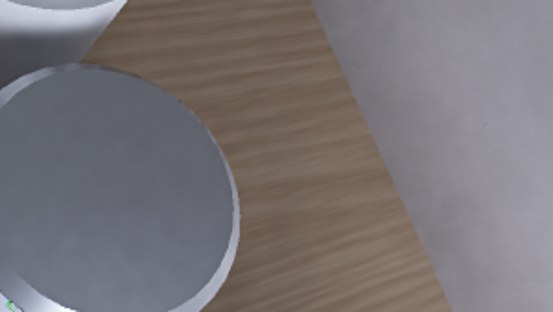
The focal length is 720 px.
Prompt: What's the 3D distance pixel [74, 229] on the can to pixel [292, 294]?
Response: 17.1cm

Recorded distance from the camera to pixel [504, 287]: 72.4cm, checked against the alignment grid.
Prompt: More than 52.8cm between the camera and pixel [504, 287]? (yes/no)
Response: Yes

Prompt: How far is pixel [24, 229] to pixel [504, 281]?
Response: 63.6cm

